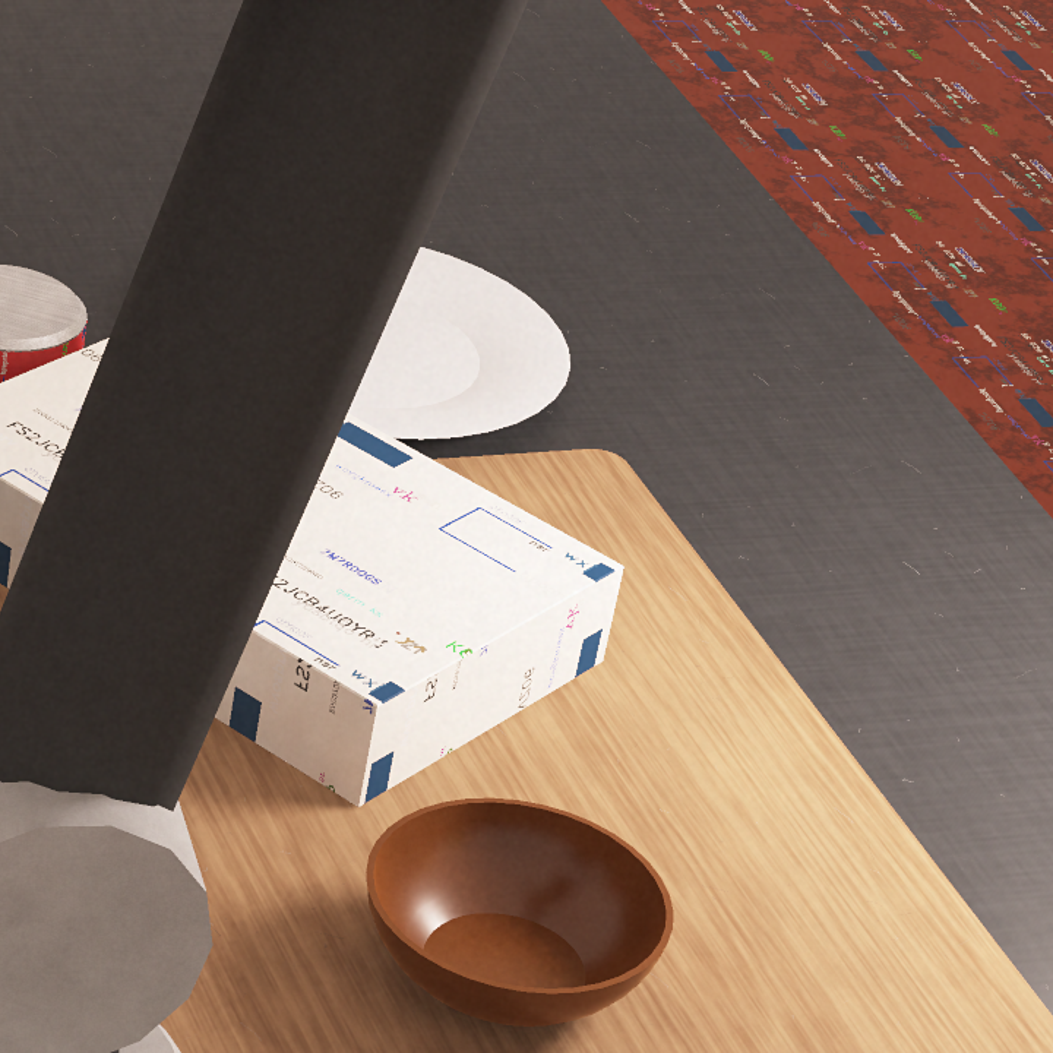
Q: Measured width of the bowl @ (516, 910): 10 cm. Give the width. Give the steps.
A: Physical span = 10.0 cm, as given
No estimate is needed, so the answer is 10.0 cm.
